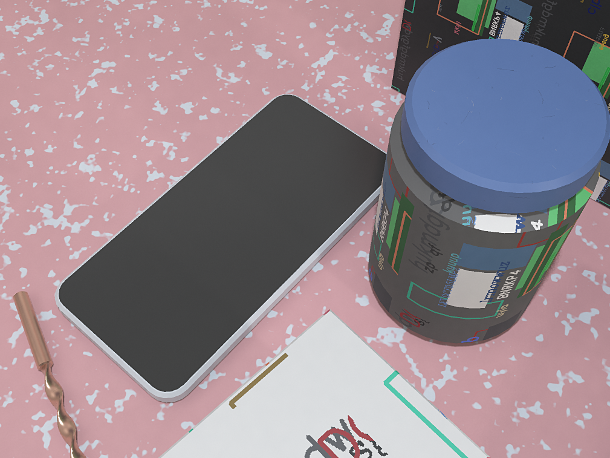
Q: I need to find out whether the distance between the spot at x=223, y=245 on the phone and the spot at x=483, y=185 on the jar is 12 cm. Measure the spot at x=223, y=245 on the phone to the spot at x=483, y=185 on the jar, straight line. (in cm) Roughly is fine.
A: roughly 14 cm
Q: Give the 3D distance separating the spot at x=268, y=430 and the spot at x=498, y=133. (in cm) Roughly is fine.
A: roughly 12 cm
